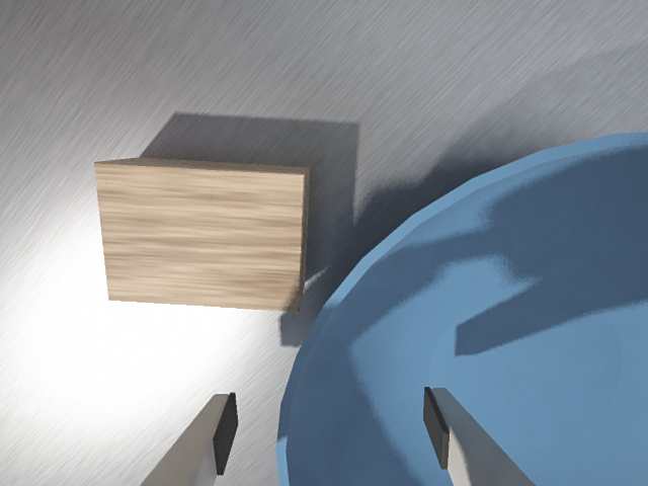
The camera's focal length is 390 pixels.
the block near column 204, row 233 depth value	4.8 in.
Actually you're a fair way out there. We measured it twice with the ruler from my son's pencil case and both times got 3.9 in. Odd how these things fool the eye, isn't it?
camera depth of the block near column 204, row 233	3.9 in.
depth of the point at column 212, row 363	5.3 in.
